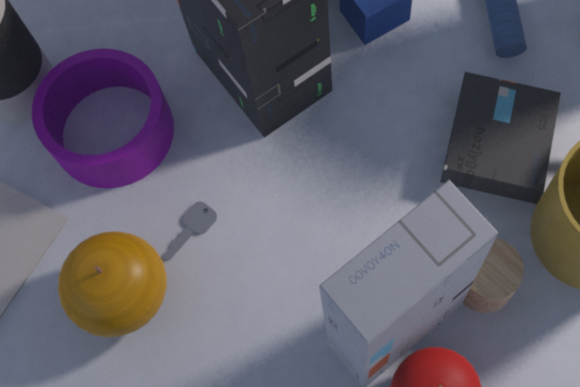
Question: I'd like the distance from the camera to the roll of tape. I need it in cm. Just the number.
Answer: 67.2

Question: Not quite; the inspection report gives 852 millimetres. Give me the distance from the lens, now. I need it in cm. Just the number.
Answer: 85.2

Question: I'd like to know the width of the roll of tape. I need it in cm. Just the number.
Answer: 11.2

